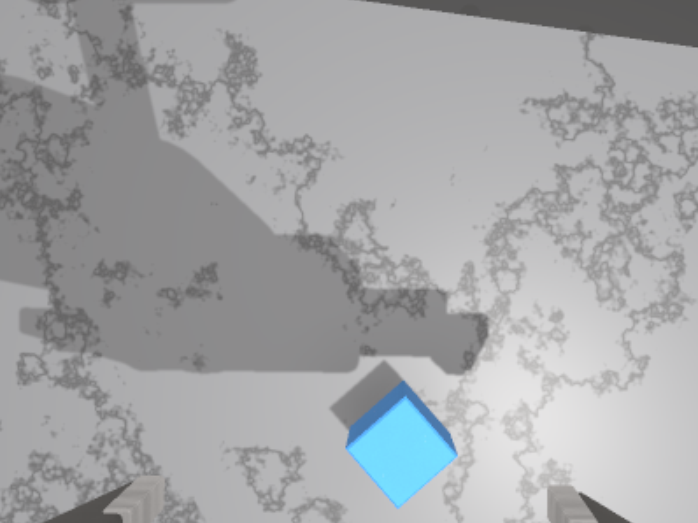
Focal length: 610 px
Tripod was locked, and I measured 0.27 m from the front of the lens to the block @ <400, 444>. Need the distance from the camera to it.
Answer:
0.27 m
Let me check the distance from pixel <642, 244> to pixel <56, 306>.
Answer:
~0.296 m
